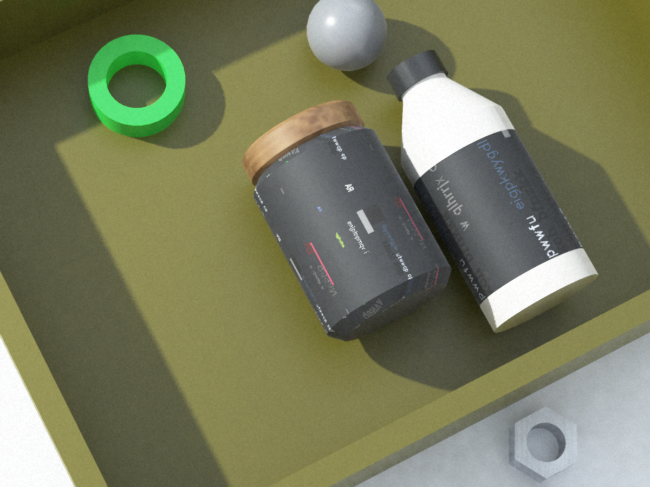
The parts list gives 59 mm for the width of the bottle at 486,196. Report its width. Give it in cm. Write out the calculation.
Actual span ≈ 5.9 cm (given)
There's nothing to calculate: the width is 5.9 cm.
